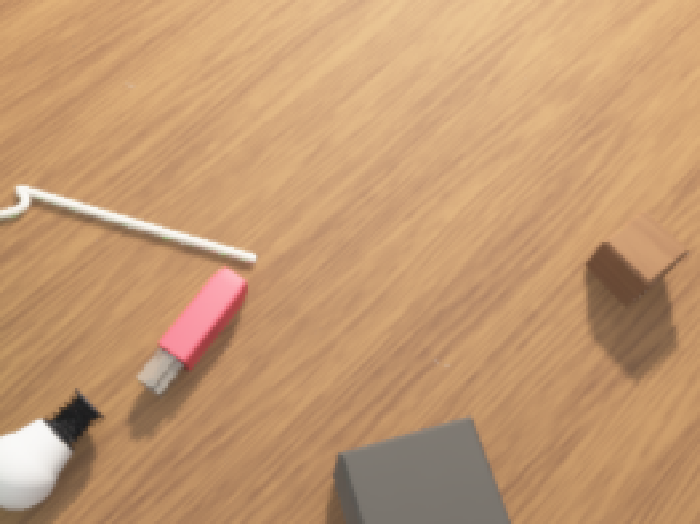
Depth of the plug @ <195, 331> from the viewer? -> approximately 30.4 cm
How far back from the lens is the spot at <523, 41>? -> approximately 39.3 cm
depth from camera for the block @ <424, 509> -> approximately 24.8 cm
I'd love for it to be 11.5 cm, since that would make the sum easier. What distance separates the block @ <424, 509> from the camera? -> approximately 24.8 cm
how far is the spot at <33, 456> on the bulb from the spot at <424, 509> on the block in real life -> approximately 13.8 cm
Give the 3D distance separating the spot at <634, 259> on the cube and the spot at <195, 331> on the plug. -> approximately 17.5 cm
